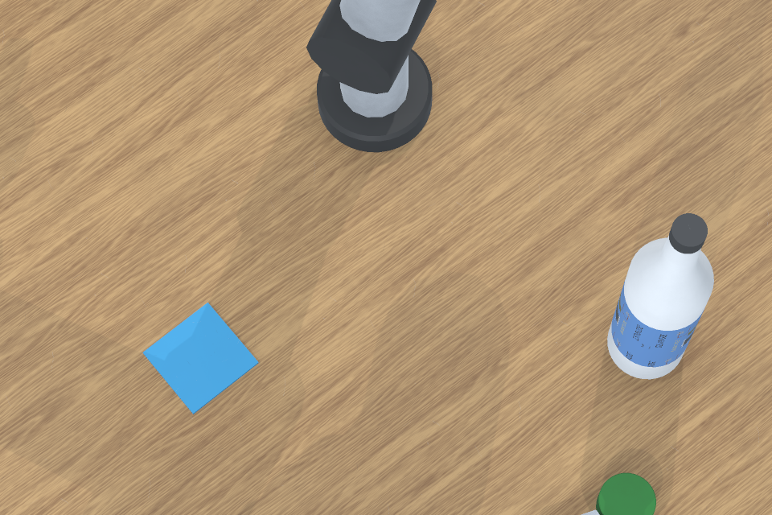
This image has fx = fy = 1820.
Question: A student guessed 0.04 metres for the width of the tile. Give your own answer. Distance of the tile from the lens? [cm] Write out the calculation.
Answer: Actual size ≈ 8.0 cm
Edges: (168, 383), (233, 332)
Apparent size = √((233 - 168)² + (383 - 332)²) = 83 px
Distance from the camera = focal length · actual size / apparent size = 1820 · 8.0 / 83 = 175.4 cm
